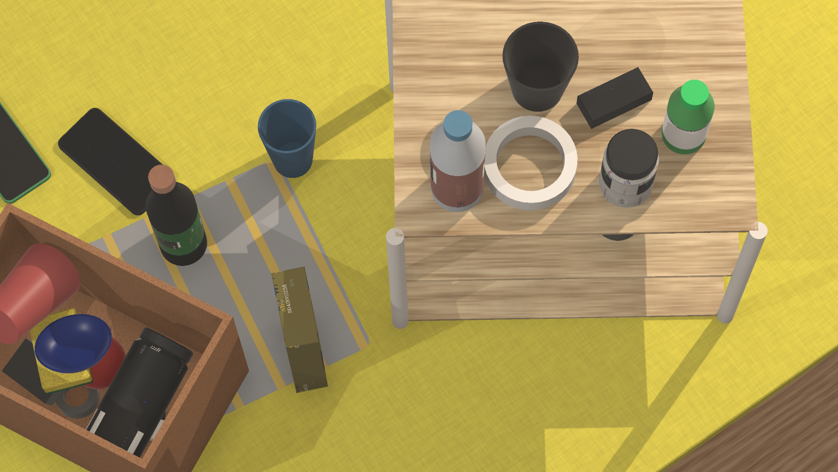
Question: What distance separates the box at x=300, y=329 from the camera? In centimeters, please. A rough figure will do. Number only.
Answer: 255

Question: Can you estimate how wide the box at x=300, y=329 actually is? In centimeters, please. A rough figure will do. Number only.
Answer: 4

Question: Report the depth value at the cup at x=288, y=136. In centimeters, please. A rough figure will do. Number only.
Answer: 281

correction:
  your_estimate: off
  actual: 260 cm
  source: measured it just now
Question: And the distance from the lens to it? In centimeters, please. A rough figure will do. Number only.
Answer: 260

